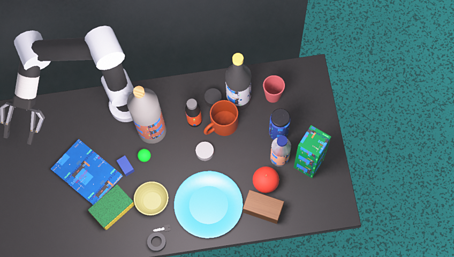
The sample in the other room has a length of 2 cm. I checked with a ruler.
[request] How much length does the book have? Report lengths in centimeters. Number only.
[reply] 18
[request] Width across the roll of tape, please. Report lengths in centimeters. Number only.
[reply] 6
